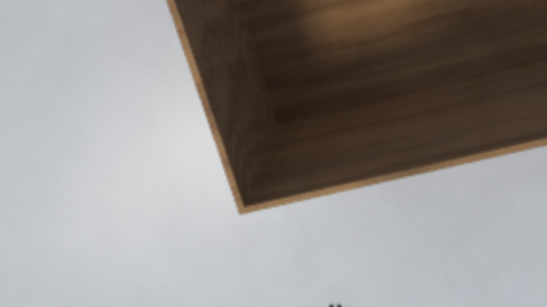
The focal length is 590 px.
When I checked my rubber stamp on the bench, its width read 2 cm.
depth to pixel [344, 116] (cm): 23
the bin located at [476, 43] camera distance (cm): 23
